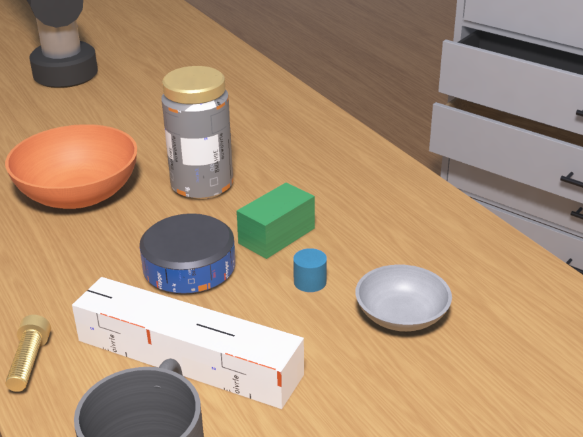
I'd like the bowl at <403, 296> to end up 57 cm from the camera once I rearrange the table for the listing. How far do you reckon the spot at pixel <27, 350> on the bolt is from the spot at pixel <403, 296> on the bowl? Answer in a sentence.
I get 31.5 cm.
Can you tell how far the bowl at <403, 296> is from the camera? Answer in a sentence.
Its depth is about 75.8 cm.
